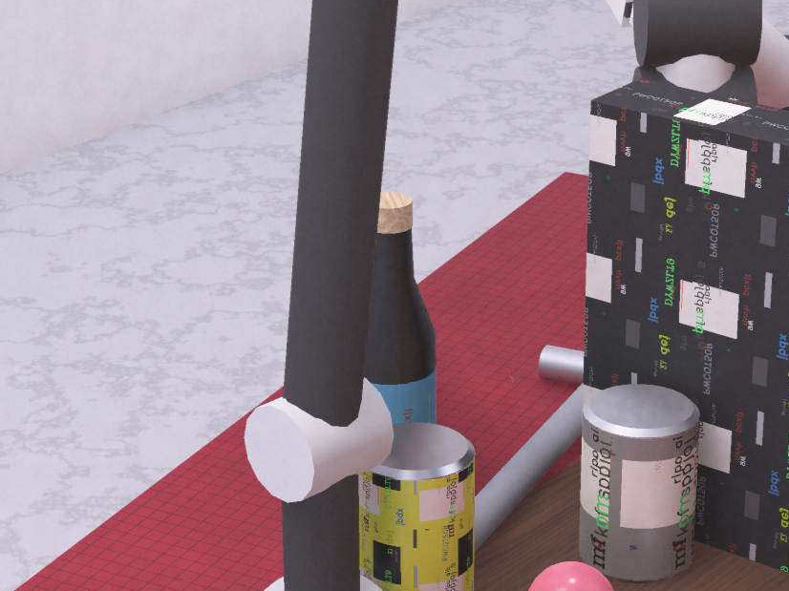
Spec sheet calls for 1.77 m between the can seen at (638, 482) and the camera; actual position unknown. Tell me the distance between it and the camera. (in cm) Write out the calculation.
Real span: about 7.2 cm
Opposite edges: (581, 480), (696, 486)
Apparent span = sqrt((696 - 581)^2 + (486 - 480)^2) = 115 px
Focal length: about 2370 px
Depth = focal length * real span / apparent span = 2370 * 7.2 / 115 = 148.4 cm
